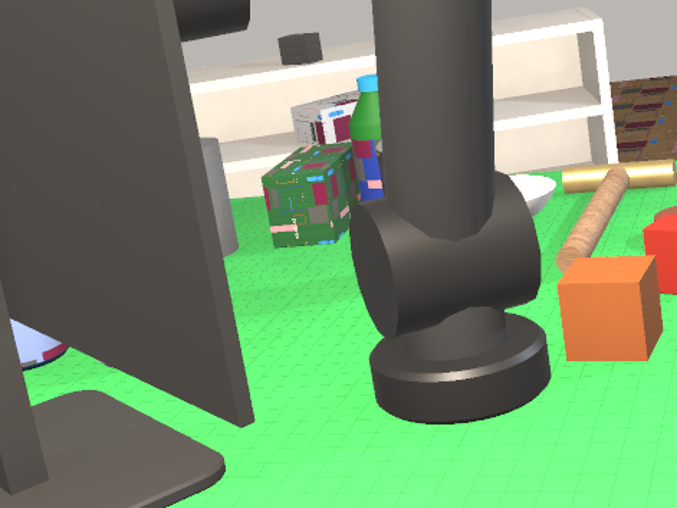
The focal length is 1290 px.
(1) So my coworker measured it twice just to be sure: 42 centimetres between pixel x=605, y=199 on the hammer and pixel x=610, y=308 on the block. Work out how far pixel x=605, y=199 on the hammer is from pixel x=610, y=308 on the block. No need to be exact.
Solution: 42 centimetres
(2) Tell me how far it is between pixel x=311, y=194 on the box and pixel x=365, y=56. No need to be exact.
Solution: approx. 108 centimetres
